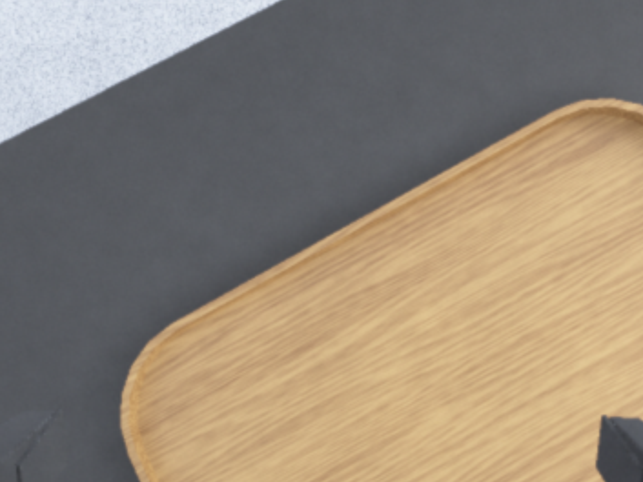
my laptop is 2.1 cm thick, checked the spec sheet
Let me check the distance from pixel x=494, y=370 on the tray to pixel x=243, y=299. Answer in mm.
About 129 mm
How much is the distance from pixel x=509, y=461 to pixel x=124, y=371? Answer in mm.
About 196 mm
